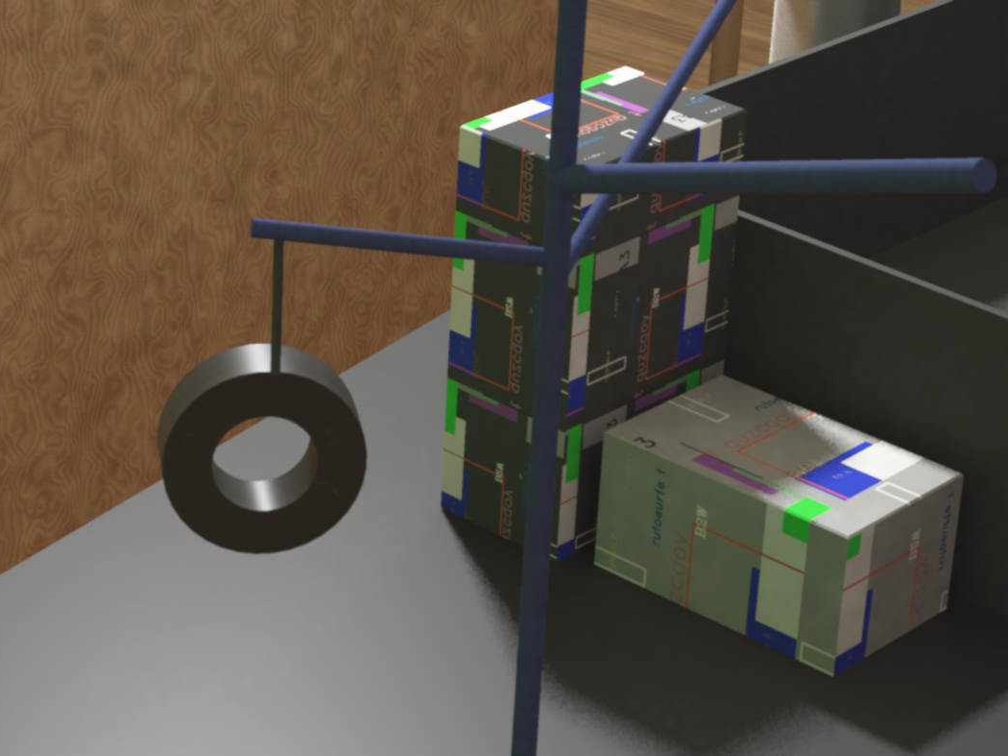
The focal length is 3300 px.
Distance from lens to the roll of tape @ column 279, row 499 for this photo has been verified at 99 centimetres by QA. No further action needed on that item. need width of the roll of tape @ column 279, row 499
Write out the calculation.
Distance from the camera: about 99.0 cm, as given
Endpoints: (162, 468), (361, 428)
Size in the image = sqrt((361 - 162)^2 + (468 - 428)^2) = 203 px
Real size = distance from the camera * size in the image / focal length = 99.0 * 203 / 3300 = 6.1 cm
